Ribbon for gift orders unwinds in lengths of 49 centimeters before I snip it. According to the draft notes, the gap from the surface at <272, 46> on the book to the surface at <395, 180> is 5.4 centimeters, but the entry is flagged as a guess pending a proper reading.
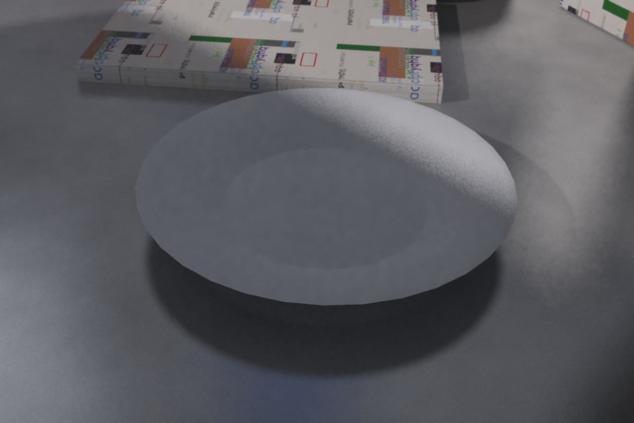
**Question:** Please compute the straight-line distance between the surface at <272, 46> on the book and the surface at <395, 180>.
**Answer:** 13.2 centimeters.

